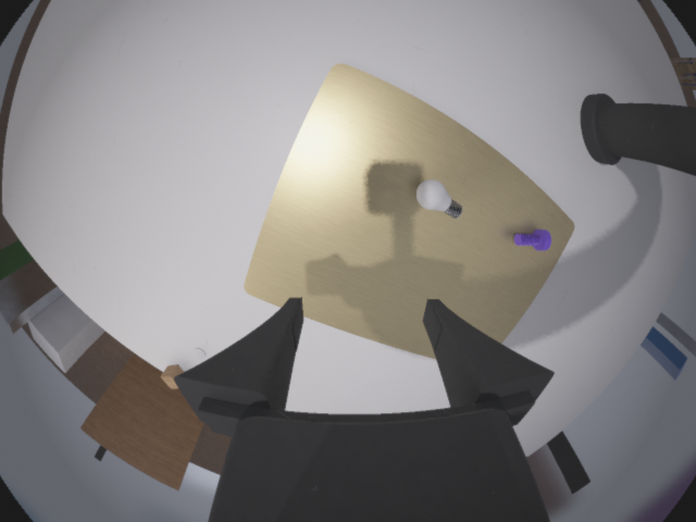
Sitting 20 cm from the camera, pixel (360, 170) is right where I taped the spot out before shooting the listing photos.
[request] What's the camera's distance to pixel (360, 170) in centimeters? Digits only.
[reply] 20
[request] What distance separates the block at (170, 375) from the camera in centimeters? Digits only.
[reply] 26.5
